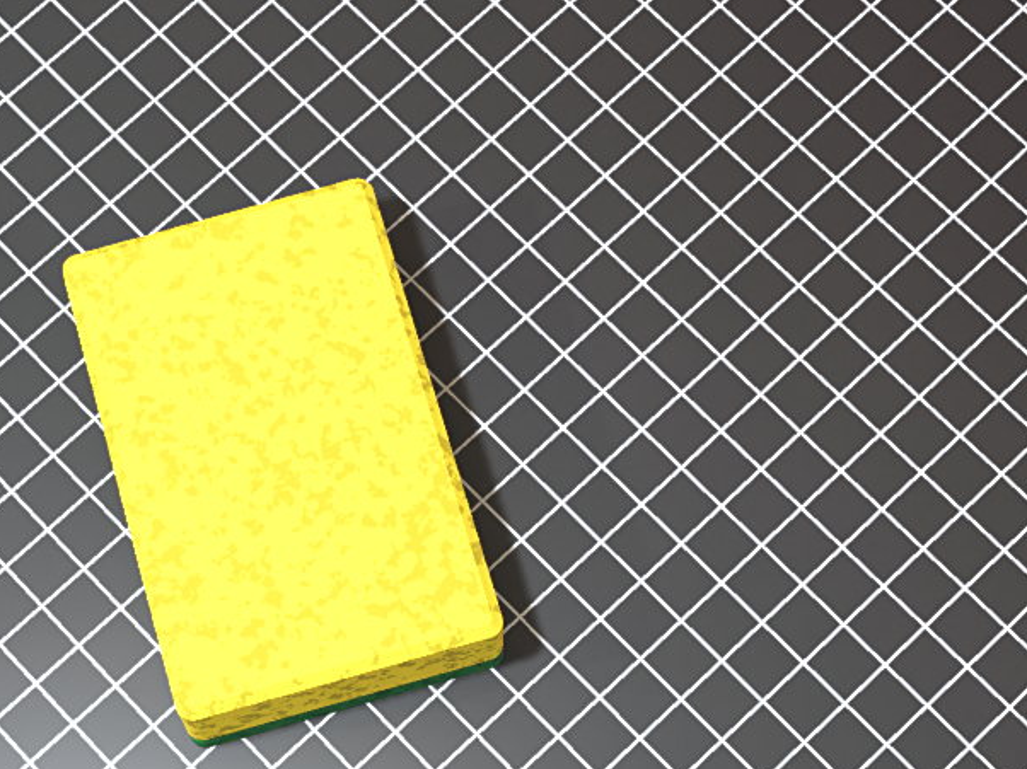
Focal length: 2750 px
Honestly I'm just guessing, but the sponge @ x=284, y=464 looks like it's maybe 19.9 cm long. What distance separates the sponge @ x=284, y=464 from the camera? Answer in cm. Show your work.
Actual span ≈ 9.8 cm
Opposite edges: (216, 217), (351, 706)
Span in pixels = √((351 − 216)² + (706 − 217)²) = 507 px
Distance = focal length × actual span ÷ span in pixels = 2750 × 9.8 ÷ 507 = 53.2 cm
